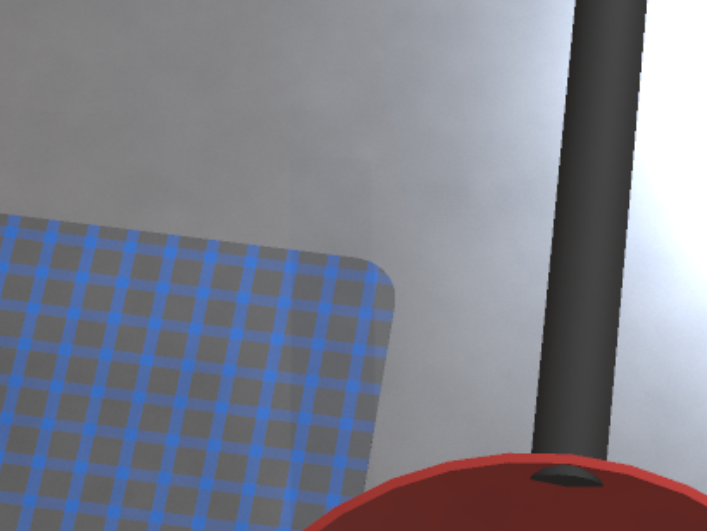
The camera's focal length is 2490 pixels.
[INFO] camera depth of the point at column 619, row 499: 71.9 cm.
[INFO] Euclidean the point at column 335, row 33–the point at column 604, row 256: 22.4 cm.
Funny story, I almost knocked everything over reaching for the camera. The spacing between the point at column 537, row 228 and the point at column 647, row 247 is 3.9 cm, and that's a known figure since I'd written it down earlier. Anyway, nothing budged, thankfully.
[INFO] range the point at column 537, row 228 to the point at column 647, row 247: 3.9 cm.
